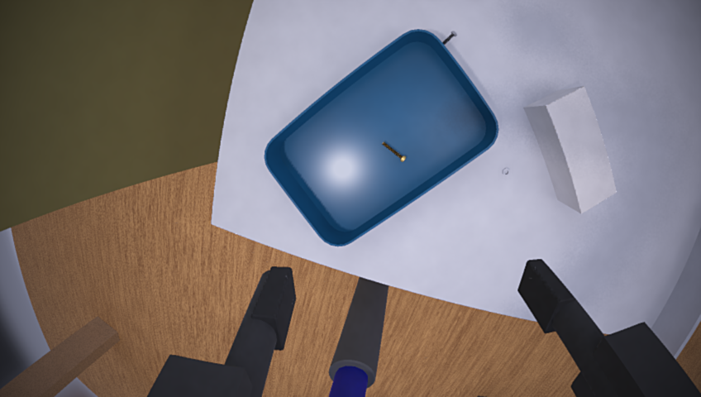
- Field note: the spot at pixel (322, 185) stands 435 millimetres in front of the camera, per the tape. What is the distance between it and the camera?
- Depth: 435 millimetres.
